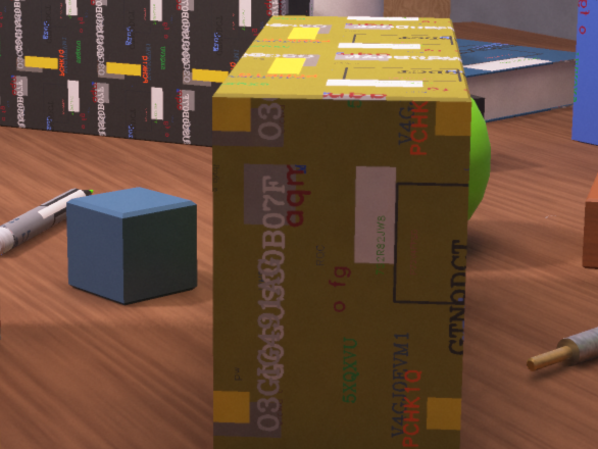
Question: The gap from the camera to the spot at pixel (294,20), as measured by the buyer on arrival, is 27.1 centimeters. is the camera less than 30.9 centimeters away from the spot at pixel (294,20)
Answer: Yes.

